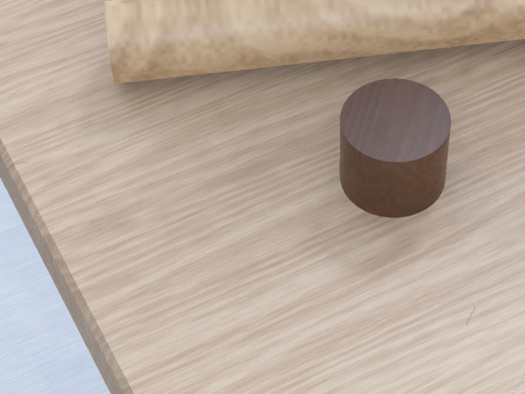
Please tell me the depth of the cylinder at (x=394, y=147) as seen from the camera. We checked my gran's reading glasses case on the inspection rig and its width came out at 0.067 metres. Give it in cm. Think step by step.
Real size ~ 2.9 cm
Endpoints: (340, 148), (447, 148)
Size in pixels = 447 - 340 = 107 px
Focal length ~ 1390 px
Depth = focal length * real size / size in pixels = 1390 * 2.9 / 107 = 37.7 cm
